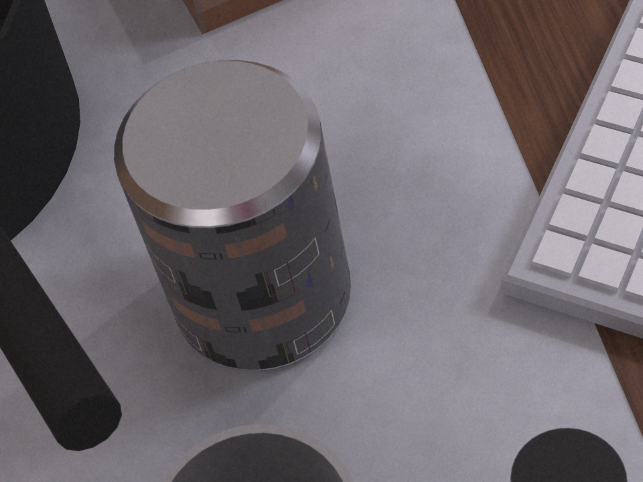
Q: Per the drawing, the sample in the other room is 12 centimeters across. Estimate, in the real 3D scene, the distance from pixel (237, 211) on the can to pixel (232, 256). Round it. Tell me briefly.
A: Approximately 2 centimeters.
